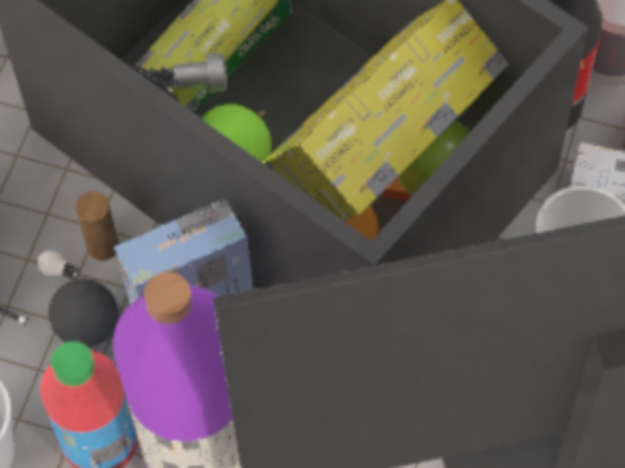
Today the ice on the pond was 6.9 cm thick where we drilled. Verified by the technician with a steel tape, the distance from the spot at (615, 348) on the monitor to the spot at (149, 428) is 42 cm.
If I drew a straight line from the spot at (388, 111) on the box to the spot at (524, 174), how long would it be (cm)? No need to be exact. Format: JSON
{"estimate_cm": 19}
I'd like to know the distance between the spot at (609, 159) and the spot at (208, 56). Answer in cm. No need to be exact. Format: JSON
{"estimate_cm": 43}
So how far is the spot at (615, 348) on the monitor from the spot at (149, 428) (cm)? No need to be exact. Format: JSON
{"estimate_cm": 42}
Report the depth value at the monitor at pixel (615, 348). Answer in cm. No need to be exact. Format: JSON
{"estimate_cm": 147}
